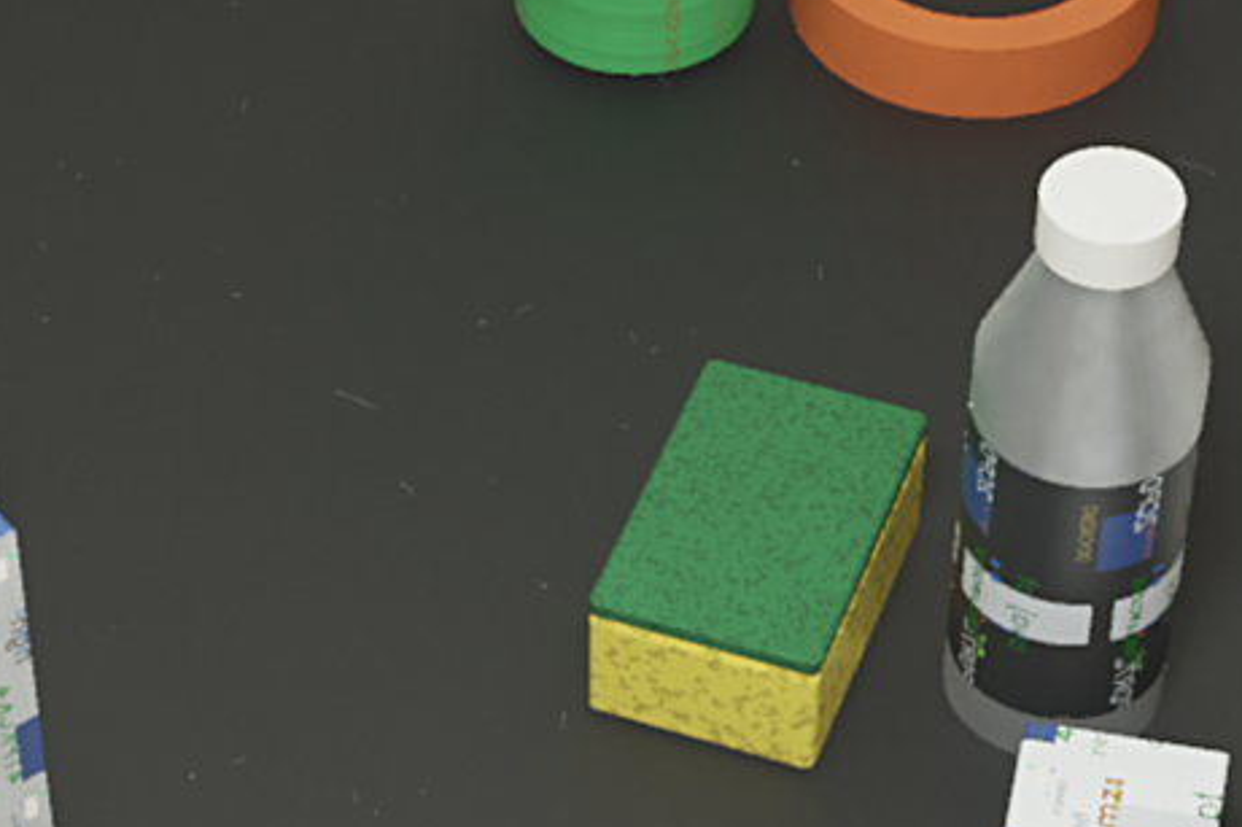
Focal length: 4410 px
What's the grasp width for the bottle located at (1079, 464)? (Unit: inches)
2 inches
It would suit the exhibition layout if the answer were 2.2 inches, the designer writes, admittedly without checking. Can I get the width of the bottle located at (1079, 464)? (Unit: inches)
2 inches
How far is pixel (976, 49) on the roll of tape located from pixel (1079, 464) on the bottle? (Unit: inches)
9.4 inches
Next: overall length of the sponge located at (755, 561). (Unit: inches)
3.7 inches
